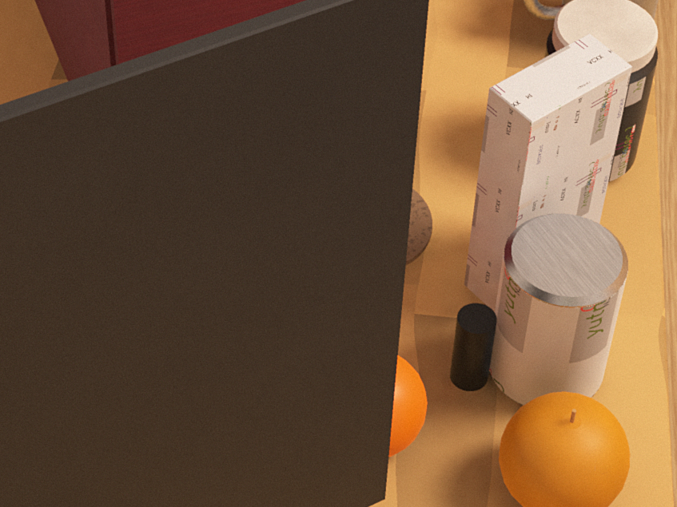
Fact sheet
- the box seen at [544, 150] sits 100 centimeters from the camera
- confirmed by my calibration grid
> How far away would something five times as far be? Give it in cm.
500 centimeters
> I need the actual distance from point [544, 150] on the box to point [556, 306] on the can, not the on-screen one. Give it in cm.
approx. 9.2 centimeters
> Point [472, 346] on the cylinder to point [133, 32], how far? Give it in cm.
approx. 27.3 centimeters
